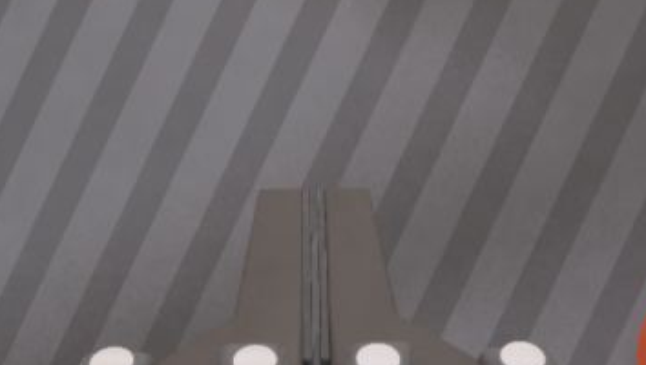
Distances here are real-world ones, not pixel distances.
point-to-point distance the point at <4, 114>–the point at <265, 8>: 9.3 cm.
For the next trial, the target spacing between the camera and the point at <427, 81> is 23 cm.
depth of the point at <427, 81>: 33.1 cm.
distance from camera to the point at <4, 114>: 33.9 cm.
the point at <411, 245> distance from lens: 33.4 cm.
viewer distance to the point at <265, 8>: 33.3 cm.
